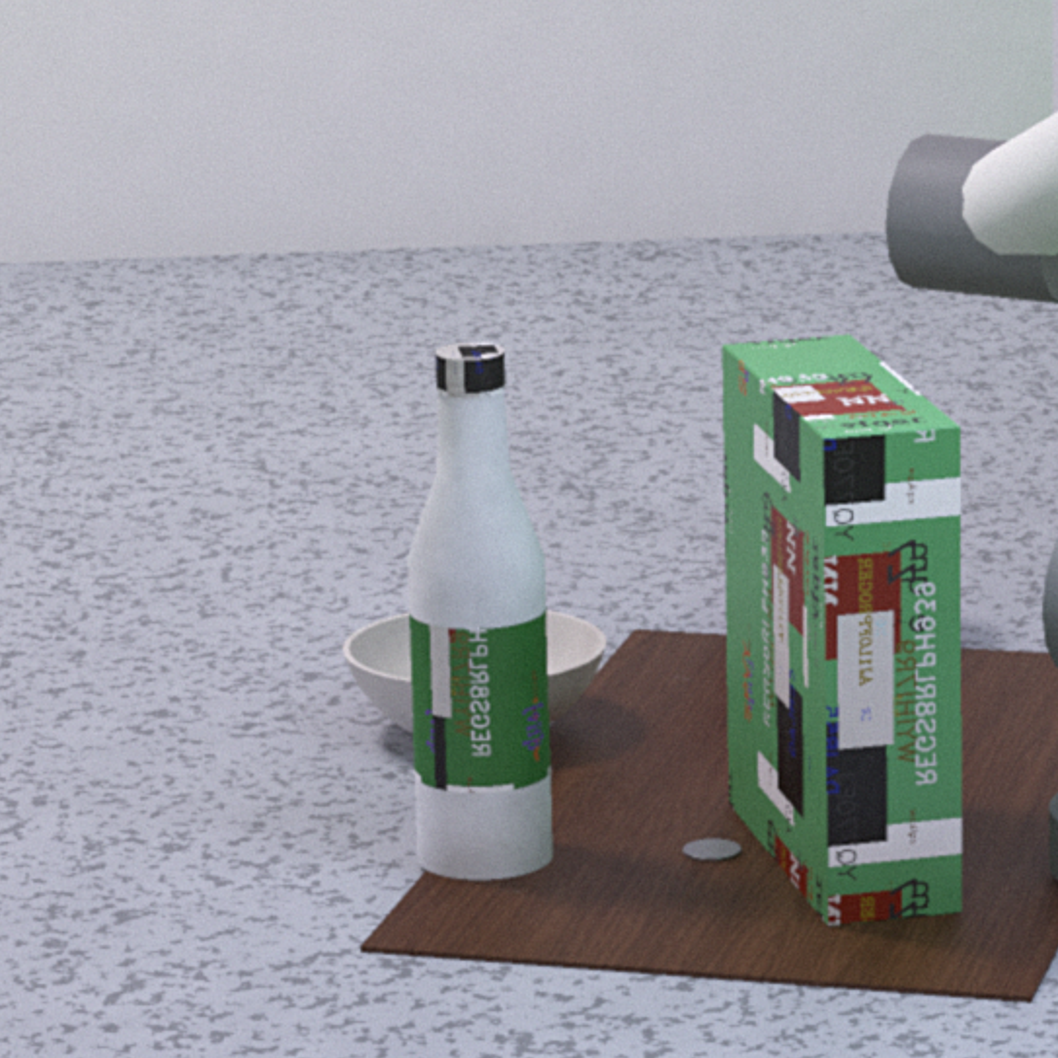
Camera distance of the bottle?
approx. 2.28m

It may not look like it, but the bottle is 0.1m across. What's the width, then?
0.1m

